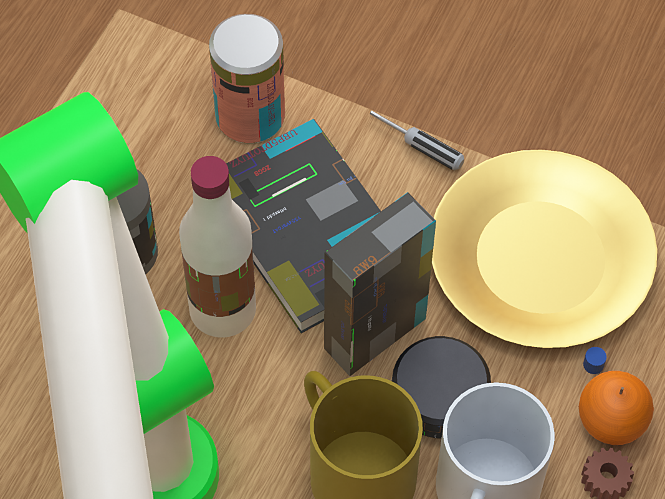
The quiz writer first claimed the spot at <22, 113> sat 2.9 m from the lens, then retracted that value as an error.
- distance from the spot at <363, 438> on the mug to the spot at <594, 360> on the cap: 0.21 m
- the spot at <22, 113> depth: 2.54 m
